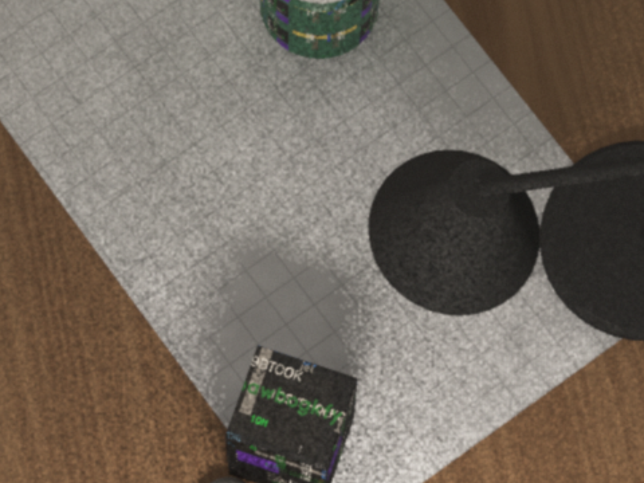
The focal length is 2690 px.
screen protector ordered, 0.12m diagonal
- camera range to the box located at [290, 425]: 1.8m
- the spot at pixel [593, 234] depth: 1.9m
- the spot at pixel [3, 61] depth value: 2m
